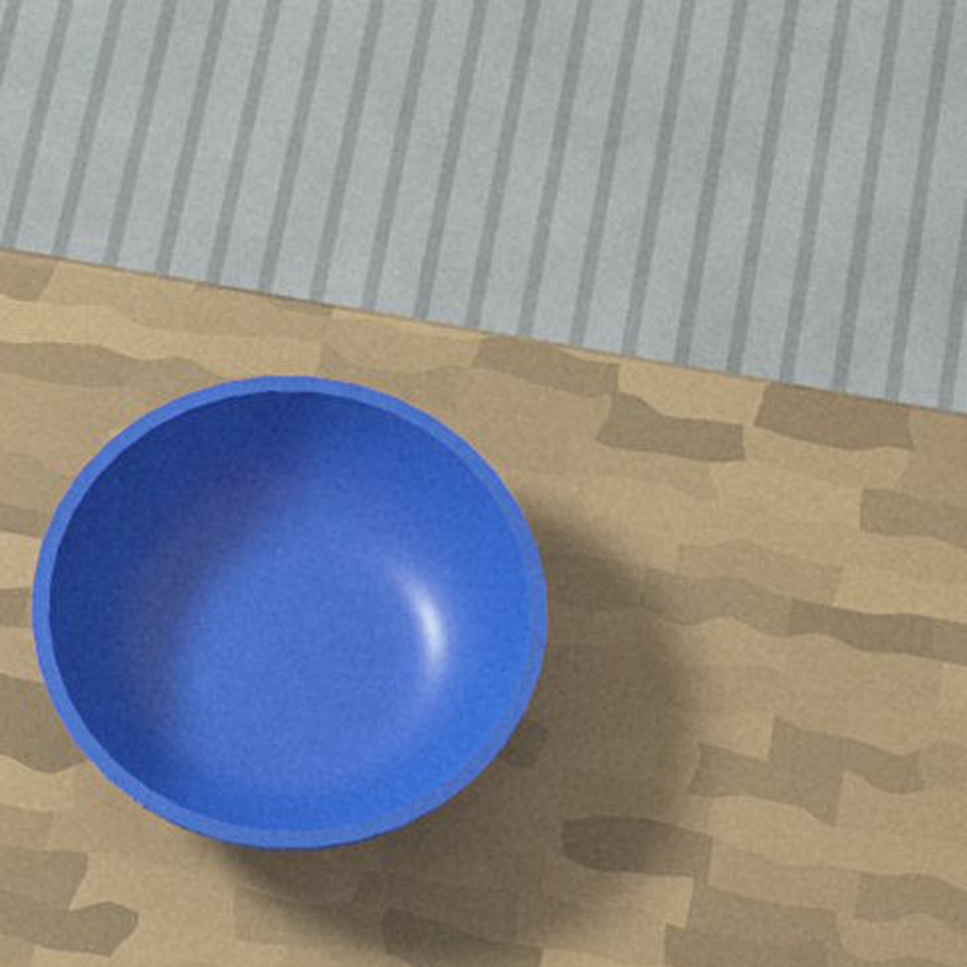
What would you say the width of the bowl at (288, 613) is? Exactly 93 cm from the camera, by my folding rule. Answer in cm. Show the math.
Distance from the camera ≈ 93.0 cm (as stated)
Edge pixels: (32, 614), (545, 614)
Size in the image = 545 - 32 = 513 px
Focal length ≈ 4490 px
Actual size = distance from the camera * size in the image / focal length = 93.0 * 513 / 4490 = 10.6 cm
